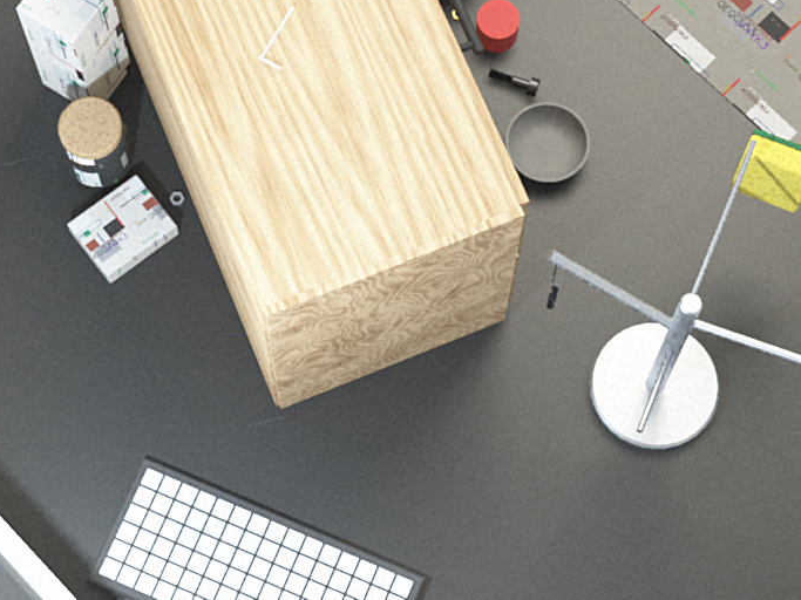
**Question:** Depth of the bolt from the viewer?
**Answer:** 2.52 m

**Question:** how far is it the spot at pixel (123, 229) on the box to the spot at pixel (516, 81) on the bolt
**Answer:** 0.44 m

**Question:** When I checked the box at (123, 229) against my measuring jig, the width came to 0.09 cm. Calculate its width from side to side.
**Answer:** It looks closer to 0.09 m, so I'd double-check that 0.09 cm.

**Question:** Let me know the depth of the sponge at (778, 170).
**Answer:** 2.24 m

